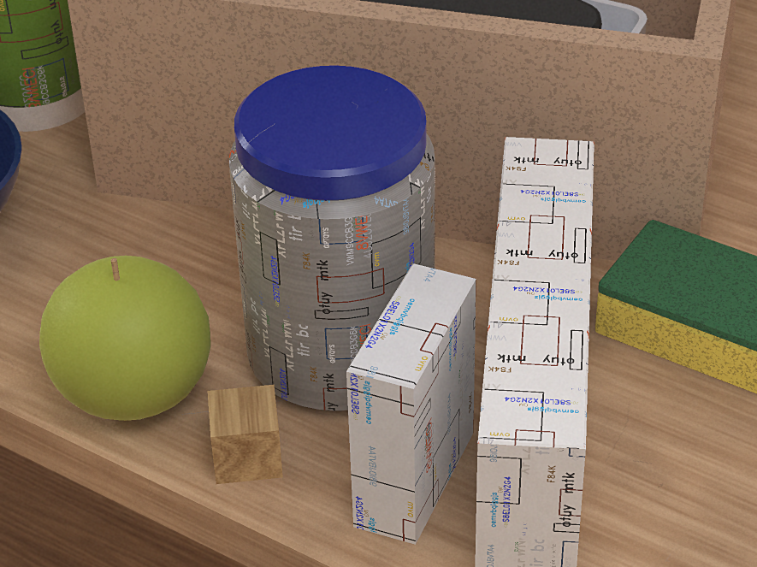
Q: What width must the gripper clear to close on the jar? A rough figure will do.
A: 8 cm
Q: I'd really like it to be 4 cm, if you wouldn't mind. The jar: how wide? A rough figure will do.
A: 8 cm
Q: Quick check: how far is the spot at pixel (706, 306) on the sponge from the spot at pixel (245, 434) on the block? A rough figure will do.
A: 21 cm
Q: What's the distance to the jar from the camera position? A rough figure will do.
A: 72 cm
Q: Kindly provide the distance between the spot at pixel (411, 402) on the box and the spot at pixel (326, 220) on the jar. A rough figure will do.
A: 9 cm
